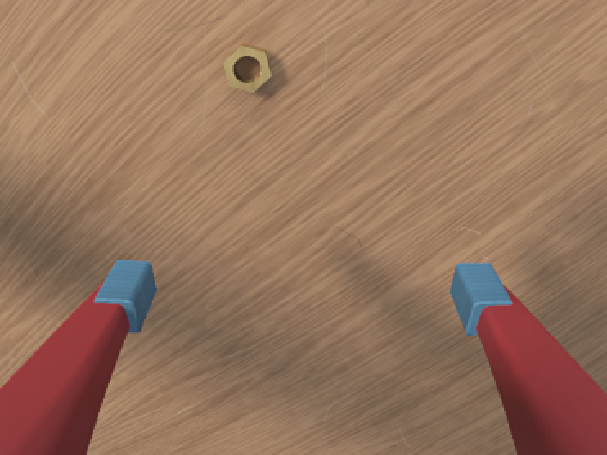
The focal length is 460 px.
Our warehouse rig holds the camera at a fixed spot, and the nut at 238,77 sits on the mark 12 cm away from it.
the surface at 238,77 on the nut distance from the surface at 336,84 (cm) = 2.8
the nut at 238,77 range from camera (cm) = 12
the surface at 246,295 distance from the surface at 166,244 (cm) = 3.3
